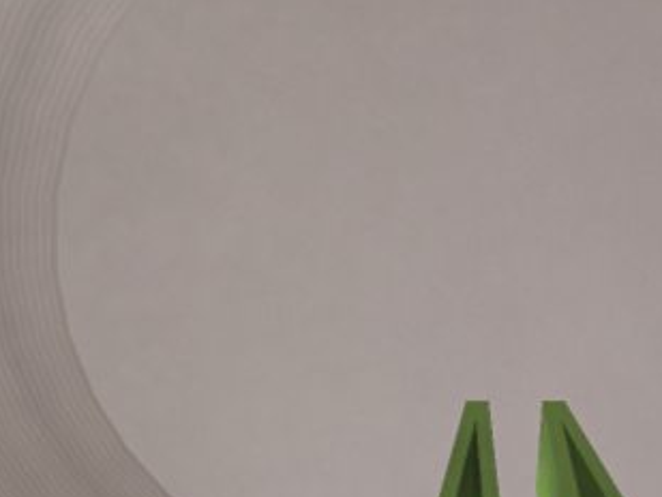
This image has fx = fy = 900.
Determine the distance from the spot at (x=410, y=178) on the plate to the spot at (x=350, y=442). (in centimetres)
5.2

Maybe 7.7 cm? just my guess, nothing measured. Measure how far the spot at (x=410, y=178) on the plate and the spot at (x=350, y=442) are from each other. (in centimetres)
5.2

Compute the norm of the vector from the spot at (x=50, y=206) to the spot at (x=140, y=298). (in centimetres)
2

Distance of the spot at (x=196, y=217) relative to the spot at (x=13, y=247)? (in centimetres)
2.9

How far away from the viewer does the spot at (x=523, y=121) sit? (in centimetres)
13.6

